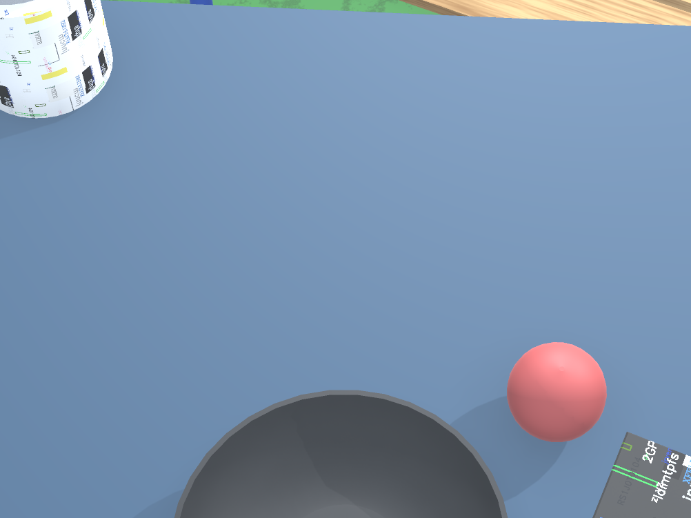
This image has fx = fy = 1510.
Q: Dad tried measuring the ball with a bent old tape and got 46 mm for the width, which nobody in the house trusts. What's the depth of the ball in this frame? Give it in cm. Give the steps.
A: Physical span: about 5.5 cm
Edge pixels: (507, 392), (606, 392)
Span in the image = 606 - 507 = 99 px
Distance = focal length * physical span / span in the image = 1510 * 5.5 / 99 = 83.9 cm
